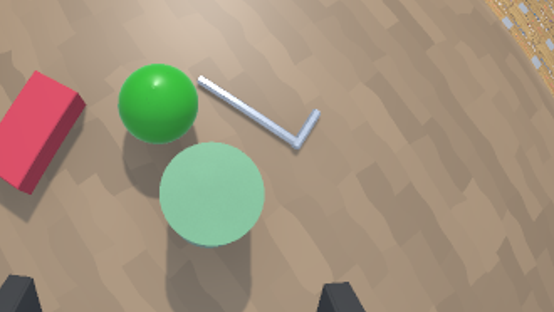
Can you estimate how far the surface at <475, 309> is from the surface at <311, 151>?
14.5 cm

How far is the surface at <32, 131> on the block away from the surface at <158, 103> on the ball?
7.1 cm

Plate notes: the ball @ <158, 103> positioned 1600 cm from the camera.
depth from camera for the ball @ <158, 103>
I think there's been a mix-up: it looks like 16 cm, not 1600 cm.

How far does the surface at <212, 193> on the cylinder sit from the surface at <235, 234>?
1.8 cm

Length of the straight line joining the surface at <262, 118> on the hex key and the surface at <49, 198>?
12.2 cm

